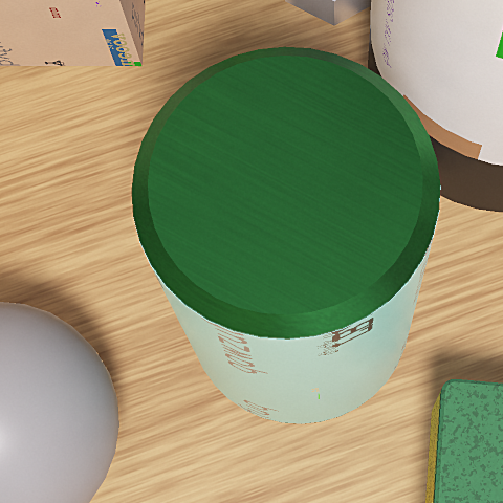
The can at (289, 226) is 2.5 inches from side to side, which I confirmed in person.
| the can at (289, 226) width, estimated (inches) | 2.5 |
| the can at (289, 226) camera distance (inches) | 10 |
